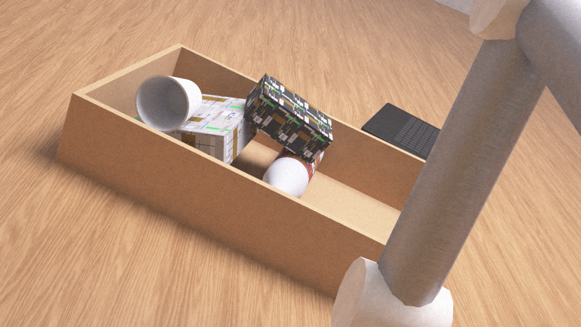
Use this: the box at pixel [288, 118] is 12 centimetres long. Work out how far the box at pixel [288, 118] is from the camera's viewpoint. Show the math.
Physical size = 12.0 cm (given)
Endpoints: (250, 92), (327, 146)
Size in pixels = √((327 − 250)² + (146 − 92)²) = 94 px
Focal length ≈ 640 px
Distance from the camera = focal length × physical size ÷ size in pixels = 640 × 12.0 ÷ 94 = 81.7 cm
